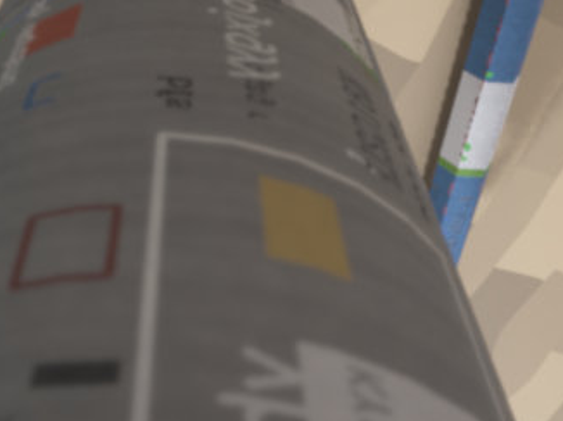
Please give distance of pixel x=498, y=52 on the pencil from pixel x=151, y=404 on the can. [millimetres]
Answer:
115 mm
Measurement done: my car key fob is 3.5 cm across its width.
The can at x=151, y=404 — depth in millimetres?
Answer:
36 mm
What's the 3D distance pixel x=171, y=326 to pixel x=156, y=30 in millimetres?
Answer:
37 mm
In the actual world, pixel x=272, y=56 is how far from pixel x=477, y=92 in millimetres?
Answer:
79 mm
